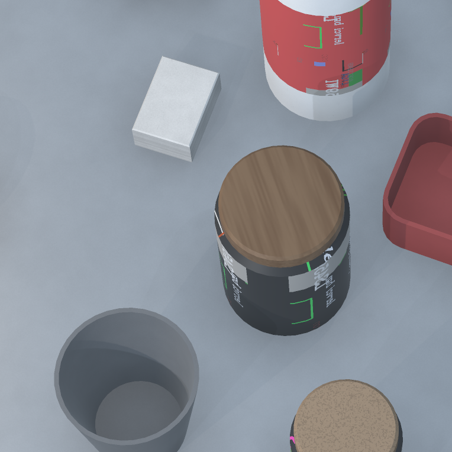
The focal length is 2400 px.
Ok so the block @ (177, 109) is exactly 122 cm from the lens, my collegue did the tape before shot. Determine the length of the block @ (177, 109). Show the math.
Distance from the camera = 122.0 cm (given)
Edge pixels: (159, 152), (194, 65)
Apparent size = √((194 - 159)² + (152 - 65)²) = 94 px
Real size = distance from the camera × apparent size / focal length = 122.0 × 94 / 2400 = 4.8 cm
